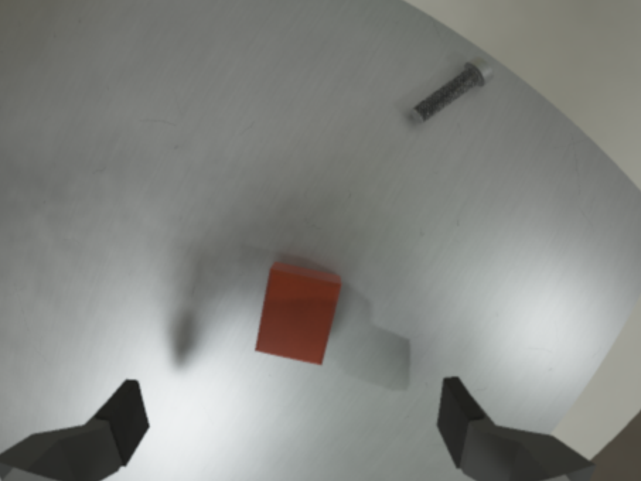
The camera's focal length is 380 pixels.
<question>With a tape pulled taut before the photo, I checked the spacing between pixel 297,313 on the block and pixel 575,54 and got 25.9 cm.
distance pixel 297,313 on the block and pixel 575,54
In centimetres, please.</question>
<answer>You said it's 25.9 cm.</answer>
